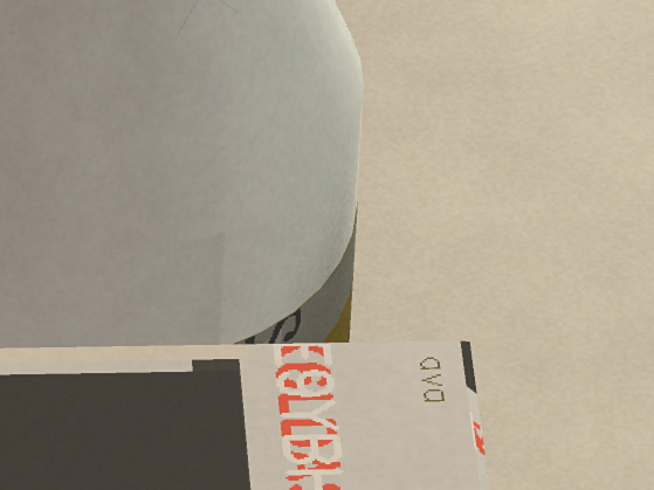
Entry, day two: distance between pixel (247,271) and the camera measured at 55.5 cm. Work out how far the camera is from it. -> 55.5 cm
